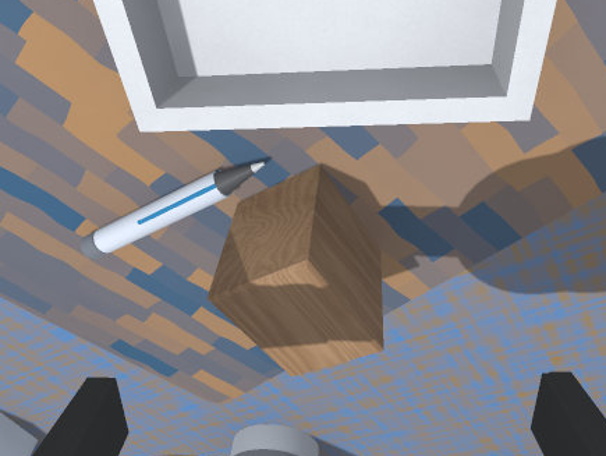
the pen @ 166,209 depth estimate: 0.18 m.
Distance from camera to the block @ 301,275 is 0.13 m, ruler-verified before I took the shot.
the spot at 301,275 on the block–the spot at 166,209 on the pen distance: 0.06 m.
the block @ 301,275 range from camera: 0.13 m.
